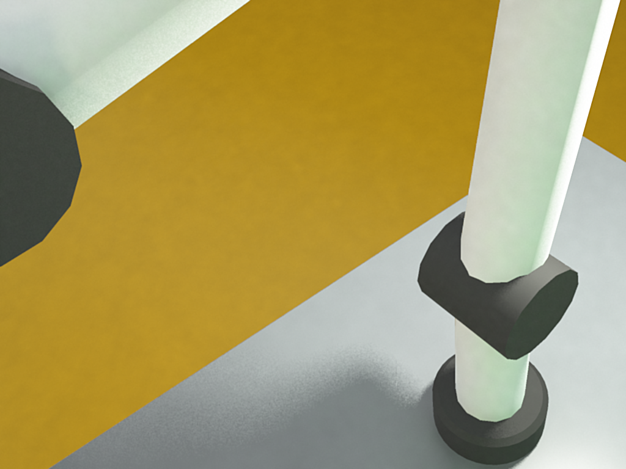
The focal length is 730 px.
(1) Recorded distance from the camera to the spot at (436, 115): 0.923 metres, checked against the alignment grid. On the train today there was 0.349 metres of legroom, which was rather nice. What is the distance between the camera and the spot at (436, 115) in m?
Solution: 0.923 metres.
